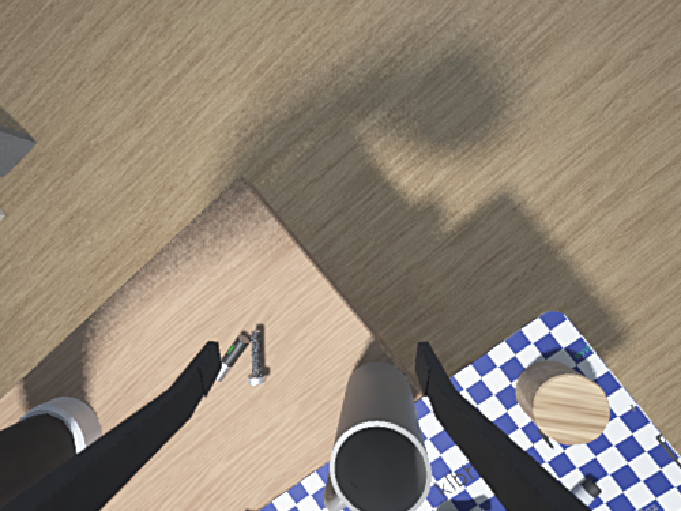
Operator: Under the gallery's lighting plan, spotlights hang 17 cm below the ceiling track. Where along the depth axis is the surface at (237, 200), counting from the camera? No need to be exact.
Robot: 31 cm
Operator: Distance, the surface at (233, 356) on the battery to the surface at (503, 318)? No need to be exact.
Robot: 83 cm
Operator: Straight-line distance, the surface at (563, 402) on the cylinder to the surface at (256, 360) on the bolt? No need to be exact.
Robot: 27 cm
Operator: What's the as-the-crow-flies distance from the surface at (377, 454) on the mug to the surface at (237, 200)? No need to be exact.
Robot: 27 cm
